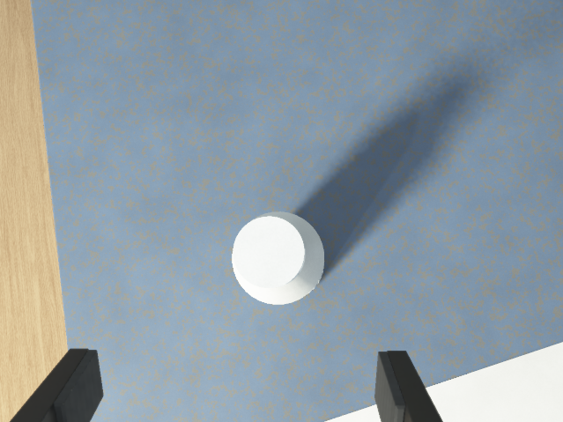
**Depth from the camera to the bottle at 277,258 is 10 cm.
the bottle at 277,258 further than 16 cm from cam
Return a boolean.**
False

